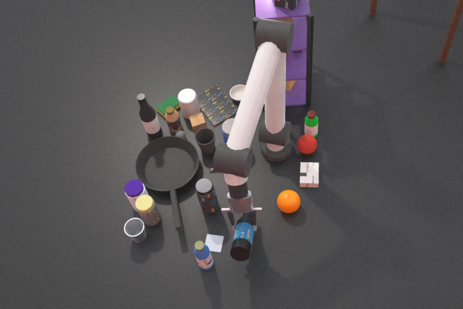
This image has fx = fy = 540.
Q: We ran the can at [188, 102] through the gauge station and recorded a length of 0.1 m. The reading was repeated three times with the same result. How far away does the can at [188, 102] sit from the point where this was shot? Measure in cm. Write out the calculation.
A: Actual size ~ 10.0 cm (your figure)
Opposite edges: (184, 89), (192, 115)
Size in pixels = sqrt((192 - 184)**2 + (115 - 89)**2) = 27 px
Depth = focal length * actual size / size in pixels = 540 * 10.0 / 27 = 200.0 cm
